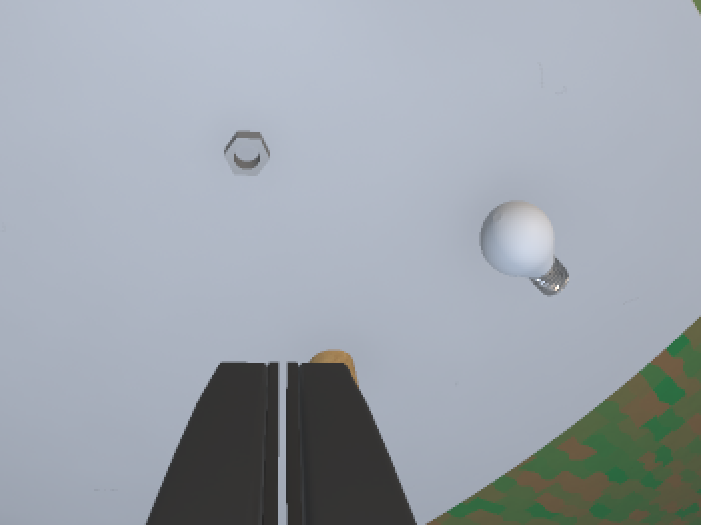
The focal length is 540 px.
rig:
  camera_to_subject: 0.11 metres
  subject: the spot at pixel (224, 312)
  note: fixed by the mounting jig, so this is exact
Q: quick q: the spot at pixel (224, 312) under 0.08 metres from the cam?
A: No
